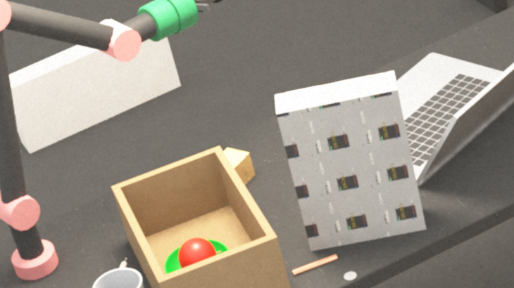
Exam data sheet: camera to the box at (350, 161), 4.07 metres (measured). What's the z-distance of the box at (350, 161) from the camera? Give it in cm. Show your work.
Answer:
Depth = 407.0 cm, as given
No estimate is needed, so the answer is 407.0 cm.
